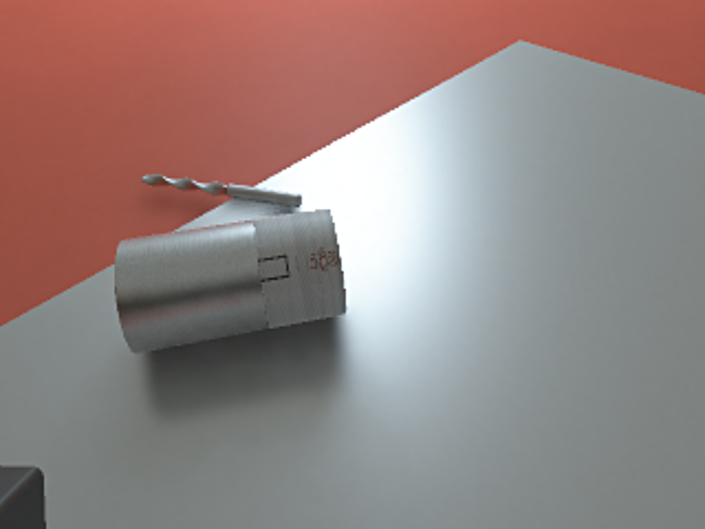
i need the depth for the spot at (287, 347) Around 19.6 cm.
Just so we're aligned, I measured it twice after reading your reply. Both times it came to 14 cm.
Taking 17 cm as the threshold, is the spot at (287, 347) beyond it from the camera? Nope.
